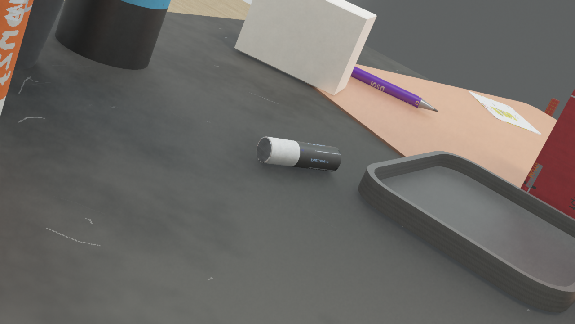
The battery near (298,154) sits 43 centimeters from the camera.
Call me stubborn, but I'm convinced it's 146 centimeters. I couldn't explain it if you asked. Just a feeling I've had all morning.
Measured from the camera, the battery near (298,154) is 43 centimeters away.
